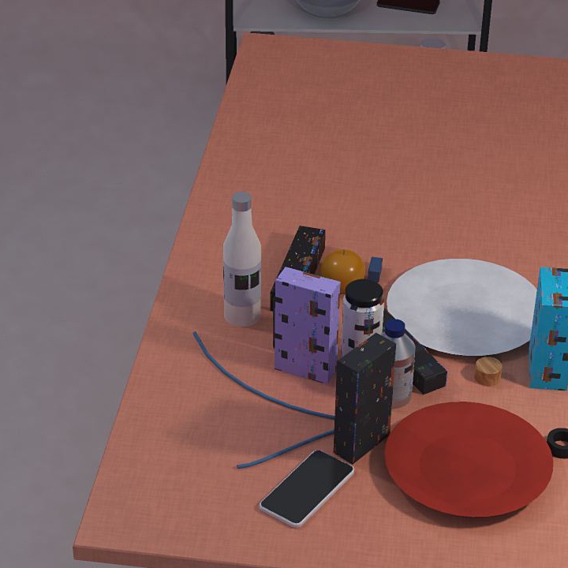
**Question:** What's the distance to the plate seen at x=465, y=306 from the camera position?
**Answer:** 8.9 feet.

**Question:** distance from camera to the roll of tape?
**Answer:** 8.1 feet.

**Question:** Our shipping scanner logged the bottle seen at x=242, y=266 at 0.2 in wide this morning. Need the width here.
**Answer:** It looks closer to 0.2 feet, so I'd double-check that 0.2 in.

